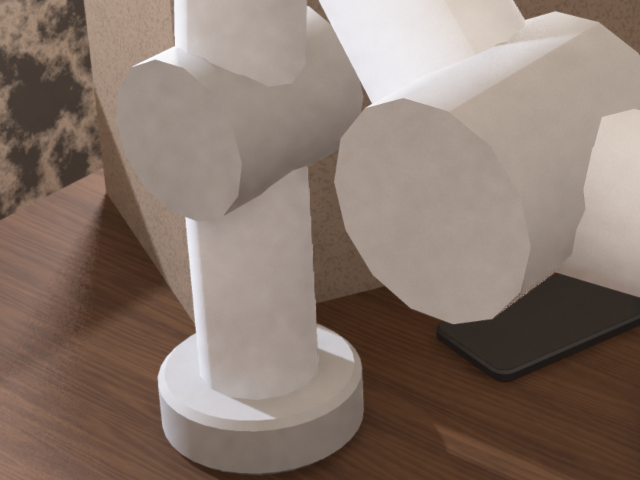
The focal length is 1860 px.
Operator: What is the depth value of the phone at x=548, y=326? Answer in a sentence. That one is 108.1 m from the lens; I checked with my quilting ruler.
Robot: It looks closer to 108.1 cm, so I'd double-check that 108.1 m.
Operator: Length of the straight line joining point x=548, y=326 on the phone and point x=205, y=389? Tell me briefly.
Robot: About 21.6 cm.
